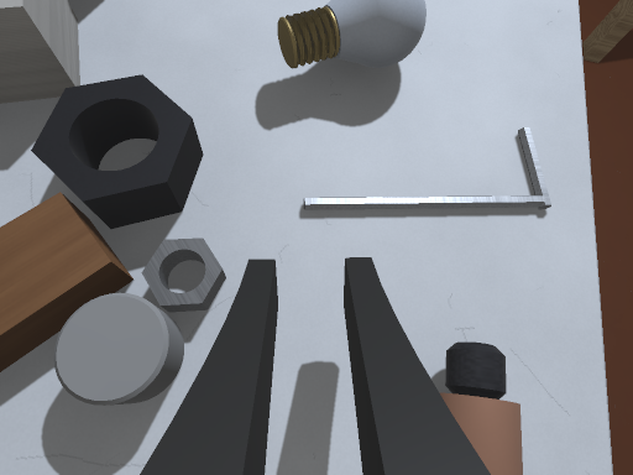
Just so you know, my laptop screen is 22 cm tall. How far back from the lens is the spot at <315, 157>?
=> 14.5 cm, roughly.
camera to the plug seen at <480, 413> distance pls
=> Depth: 9.9 cm.
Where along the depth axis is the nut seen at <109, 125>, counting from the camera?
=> Approximately 13.1 cm.
